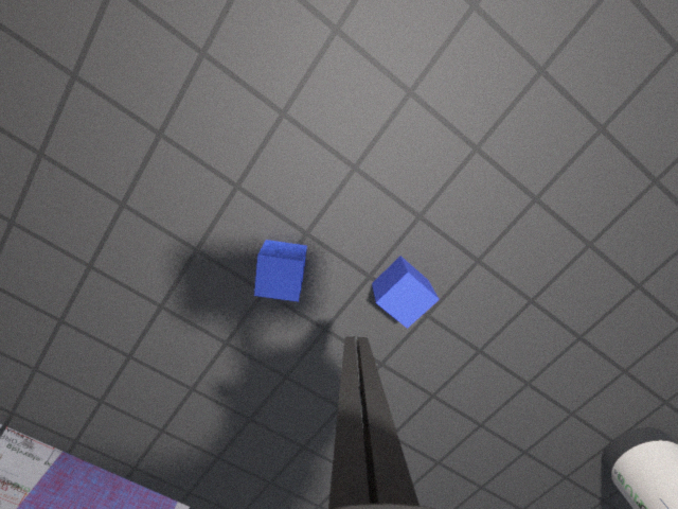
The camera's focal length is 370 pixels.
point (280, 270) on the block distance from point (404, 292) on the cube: 8.7 cm
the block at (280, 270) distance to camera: 24.7 cm
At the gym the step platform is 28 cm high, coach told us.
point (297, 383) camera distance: 32 cm
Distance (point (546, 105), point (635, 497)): 33.9 cm
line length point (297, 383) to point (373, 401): 21 cm
